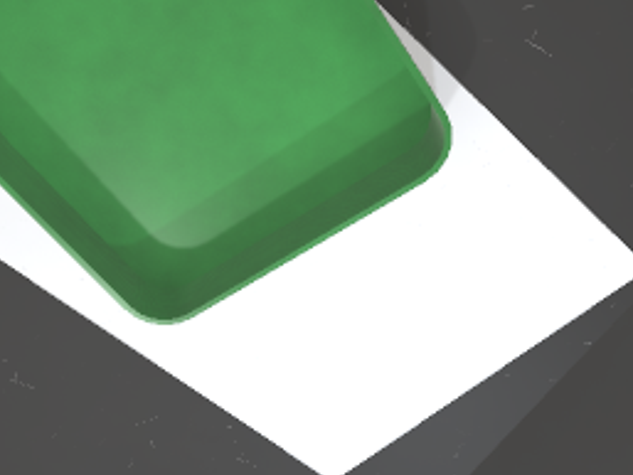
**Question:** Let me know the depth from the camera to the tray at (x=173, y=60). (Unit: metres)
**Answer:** 0.425 m.

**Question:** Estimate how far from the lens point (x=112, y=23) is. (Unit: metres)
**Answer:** 0.41 m.

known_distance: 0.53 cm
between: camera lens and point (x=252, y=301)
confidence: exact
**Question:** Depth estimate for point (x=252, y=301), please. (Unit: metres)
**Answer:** Roughly 0.529 m. The 0.53 cm figure must have the wrong number or unit.

